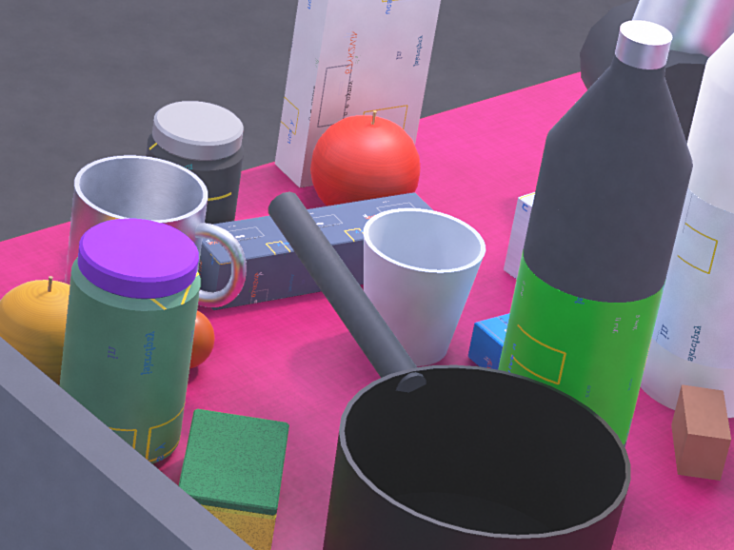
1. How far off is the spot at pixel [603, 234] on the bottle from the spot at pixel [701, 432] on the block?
About 0.2 m.
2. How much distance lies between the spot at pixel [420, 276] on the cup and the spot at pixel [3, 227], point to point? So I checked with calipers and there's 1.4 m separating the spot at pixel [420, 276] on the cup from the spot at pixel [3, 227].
1.4 m.
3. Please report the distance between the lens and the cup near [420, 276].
About 1.6 m.
